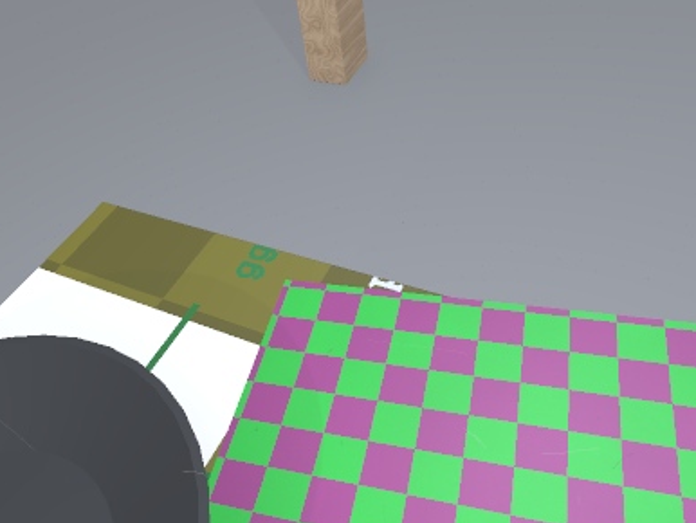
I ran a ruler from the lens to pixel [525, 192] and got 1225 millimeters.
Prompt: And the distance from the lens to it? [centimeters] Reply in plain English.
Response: That's 122.5 centimetres.

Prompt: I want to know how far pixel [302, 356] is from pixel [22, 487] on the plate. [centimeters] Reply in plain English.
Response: 7.5 centimetres

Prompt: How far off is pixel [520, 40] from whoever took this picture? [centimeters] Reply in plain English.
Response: The camera is 159.5 centimetres from pixel [520, 40].

